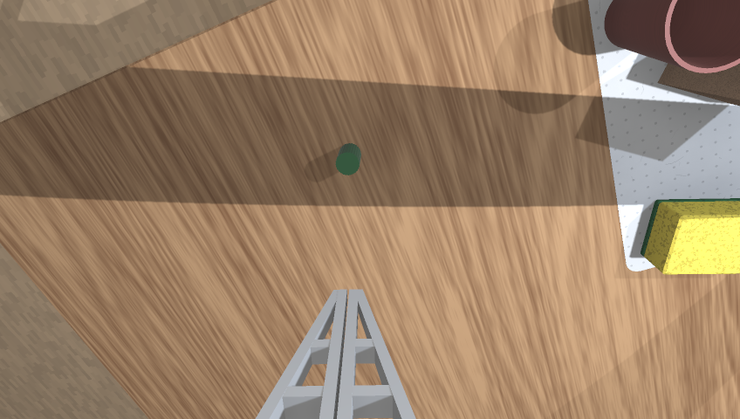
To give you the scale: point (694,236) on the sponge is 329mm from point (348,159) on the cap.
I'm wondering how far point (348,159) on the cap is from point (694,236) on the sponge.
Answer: 329mm
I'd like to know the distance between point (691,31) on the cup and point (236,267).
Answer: Around 466mm
